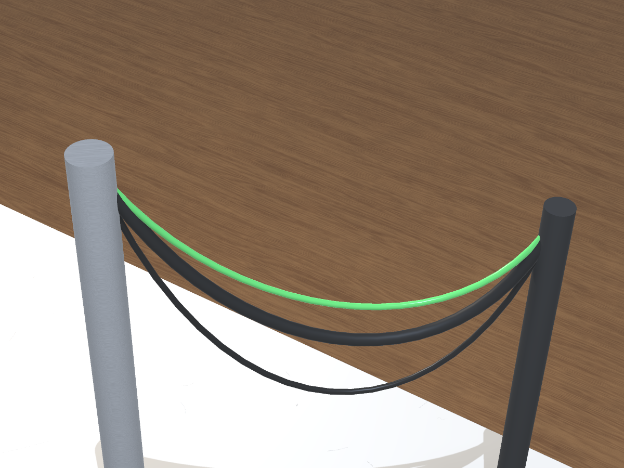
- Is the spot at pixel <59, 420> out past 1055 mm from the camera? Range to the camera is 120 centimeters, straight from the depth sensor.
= yes
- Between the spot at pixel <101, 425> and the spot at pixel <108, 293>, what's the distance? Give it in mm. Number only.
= 140
